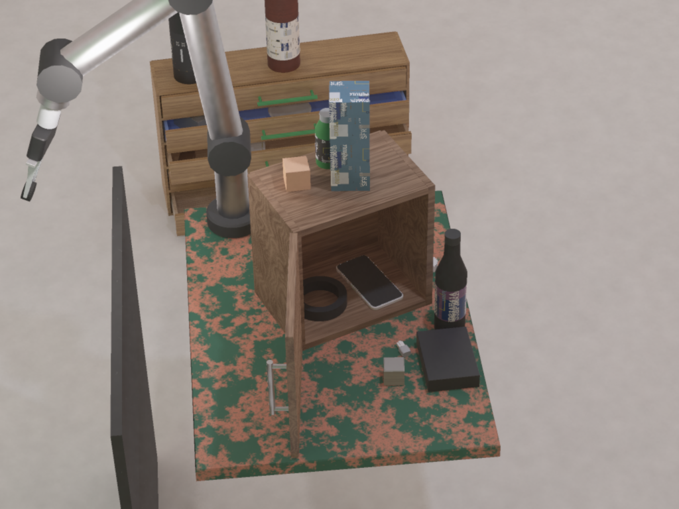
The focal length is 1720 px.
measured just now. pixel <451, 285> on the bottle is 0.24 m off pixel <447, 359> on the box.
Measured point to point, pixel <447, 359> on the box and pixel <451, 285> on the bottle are 0.24 m apart.
